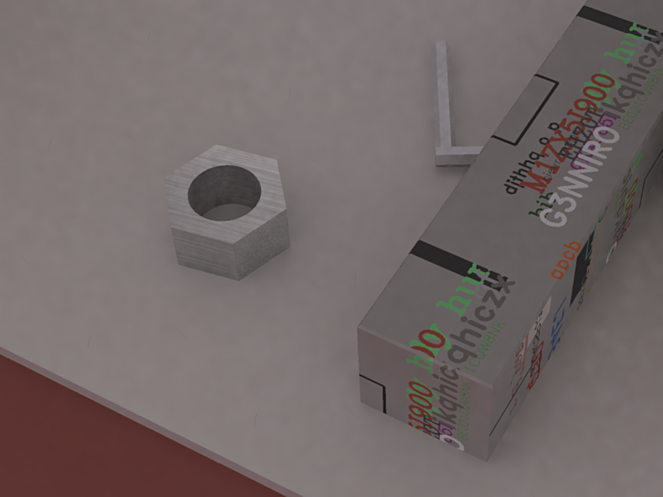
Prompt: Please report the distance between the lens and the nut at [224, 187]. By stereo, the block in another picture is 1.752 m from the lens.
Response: 0.504 m

